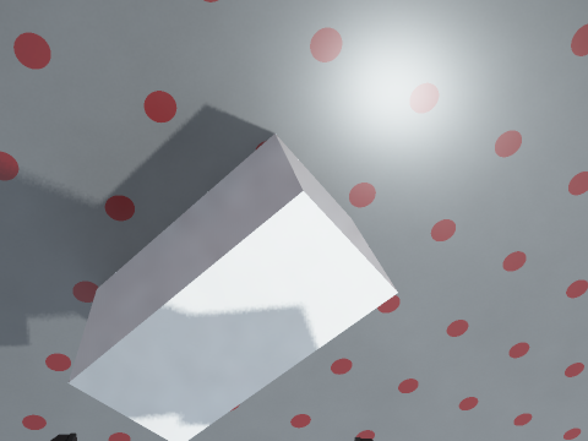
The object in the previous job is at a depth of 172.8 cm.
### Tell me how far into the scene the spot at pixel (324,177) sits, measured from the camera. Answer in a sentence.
The spot at pixel (324,177) sits 14.4 cm from the camera.

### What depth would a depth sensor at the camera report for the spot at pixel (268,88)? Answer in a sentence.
Measured from the camera, the spot at pixel (268,88) is 12.8 cm away.

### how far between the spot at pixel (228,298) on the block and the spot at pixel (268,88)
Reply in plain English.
Straight-line distance, the spot at pixel (228,298) on the block to the spot at pixel (268,88): 5.9 cm.

